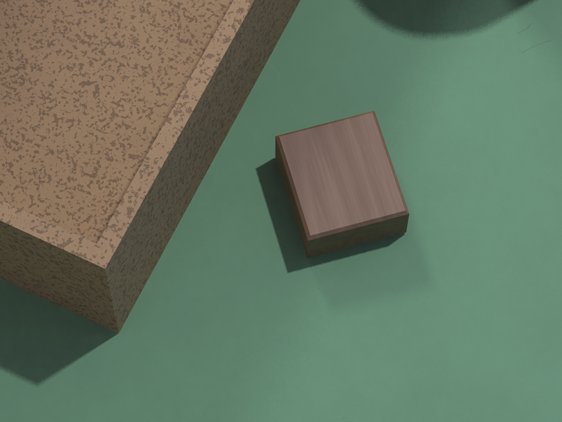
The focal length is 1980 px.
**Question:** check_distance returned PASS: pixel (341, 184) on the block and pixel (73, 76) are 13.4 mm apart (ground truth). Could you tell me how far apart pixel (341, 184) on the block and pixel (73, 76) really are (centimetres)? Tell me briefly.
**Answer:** That 13.4 mm doesn't fit this picture. I'd estimate 13.4 centimetres.

